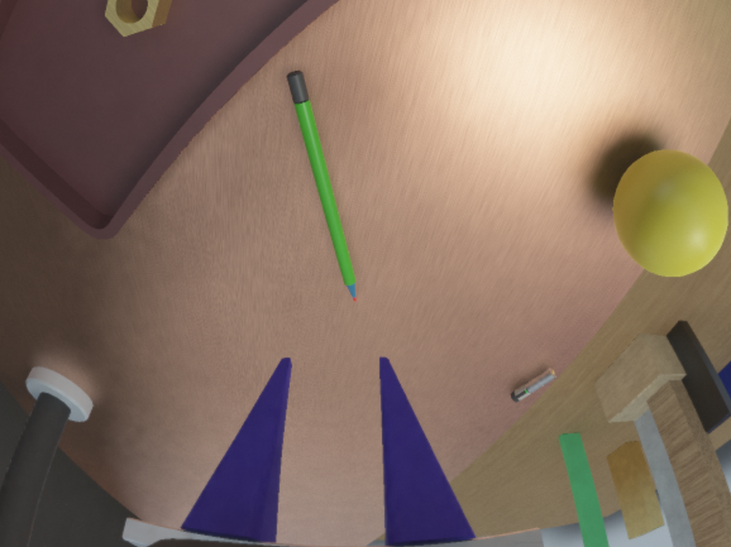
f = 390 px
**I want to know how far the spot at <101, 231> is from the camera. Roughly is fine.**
19 centimeters

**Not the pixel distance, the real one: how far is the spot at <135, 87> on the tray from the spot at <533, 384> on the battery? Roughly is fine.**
35 centimeters

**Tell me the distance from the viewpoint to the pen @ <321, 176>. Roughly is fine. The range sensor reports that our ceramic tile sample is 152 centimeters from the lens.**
18 centimeters

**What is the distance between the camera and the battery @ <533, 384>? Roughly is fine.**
31 centimeters

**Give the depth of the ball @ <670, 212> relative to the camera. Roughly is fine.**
14 centimeters

